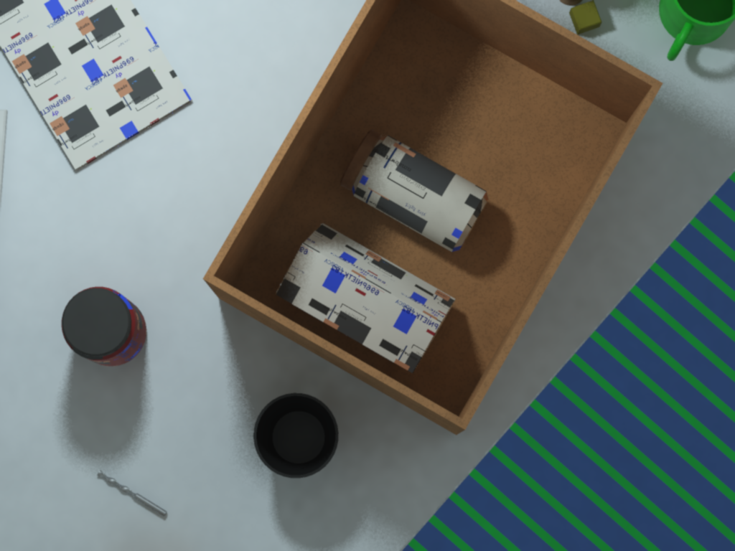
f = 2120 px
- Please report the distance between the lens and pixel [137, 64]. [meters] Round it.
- 2.3 meters
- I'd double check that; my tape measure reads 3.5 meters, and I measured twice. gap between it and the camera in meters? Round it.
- 3.5 meters
